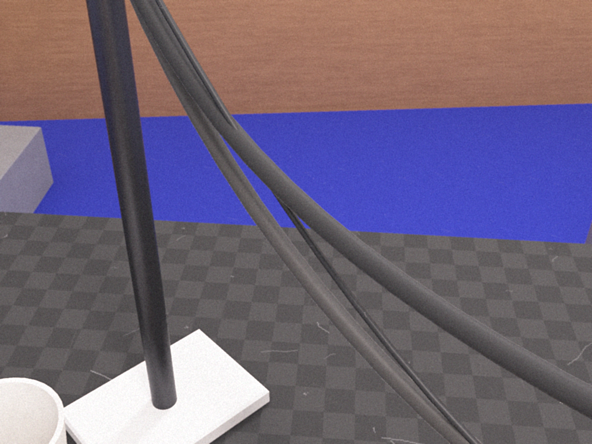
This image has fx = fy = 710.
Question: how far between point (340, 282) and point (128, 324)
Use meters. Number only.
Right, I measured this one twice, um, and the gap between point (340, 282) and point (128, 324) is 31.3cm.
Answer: 0.313

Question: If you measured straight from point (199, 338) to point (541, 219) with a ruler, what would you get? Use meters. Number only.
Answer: 1.736

